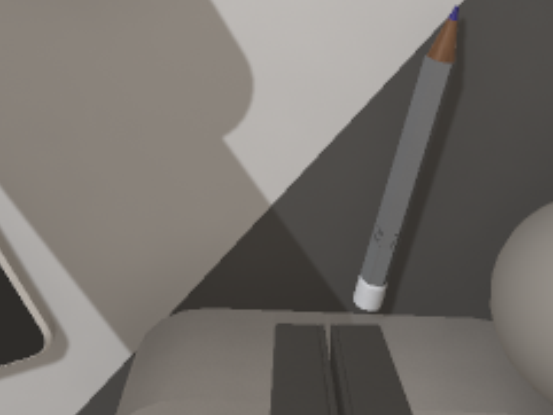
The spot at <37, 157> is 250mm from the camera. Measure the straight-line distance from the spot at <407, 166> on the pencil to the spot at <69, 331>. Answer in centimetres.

14.4 centimeters

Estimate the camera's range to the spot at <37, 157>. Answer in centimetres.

25 centimeters

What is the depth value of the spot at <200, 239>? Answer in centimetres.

26.3 centimeters

